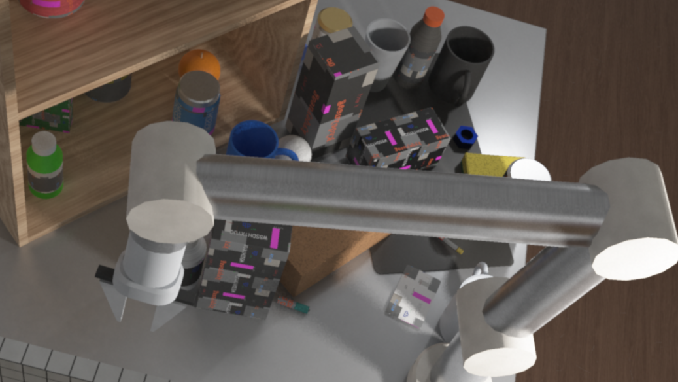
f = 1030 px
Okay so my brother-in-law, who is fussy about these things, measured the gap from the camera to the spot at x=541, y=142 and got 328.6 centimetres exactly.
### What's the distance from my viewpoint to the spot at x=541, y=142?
328.6 centimetres.

